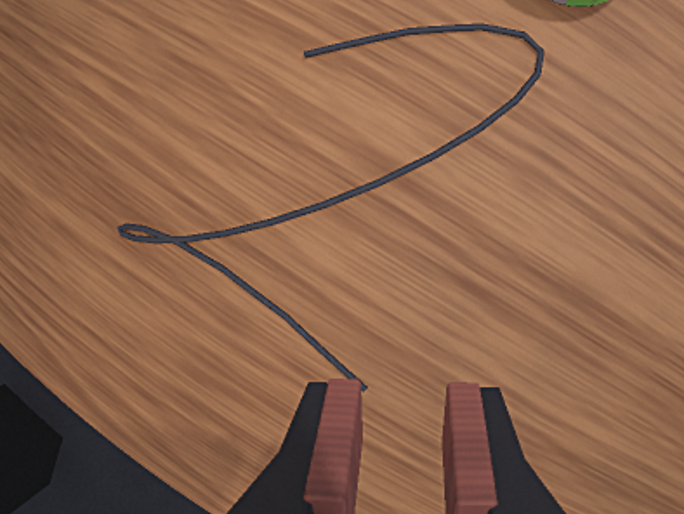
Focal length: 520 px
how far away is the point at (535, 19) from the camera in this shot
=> 25.7 cm.
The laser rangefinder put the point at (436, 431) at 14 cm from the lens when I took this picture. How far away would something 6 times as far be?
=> 84 cm.
